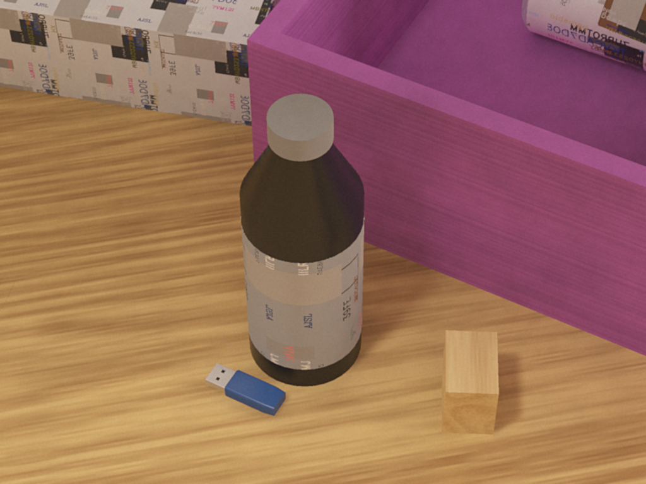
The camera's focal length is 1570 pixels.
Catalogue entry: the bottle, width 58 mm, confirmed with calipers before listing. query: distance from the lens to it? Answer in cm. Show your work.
True span = 5.8 cm (as stated)
Edges: (242, 240), (363, 240)
Span in pixels = 363 - 242 = 121 px
Distance from the camera = focal length × true span / span in pixels = 1570 × 5.8 / 121 = 75.3 cm
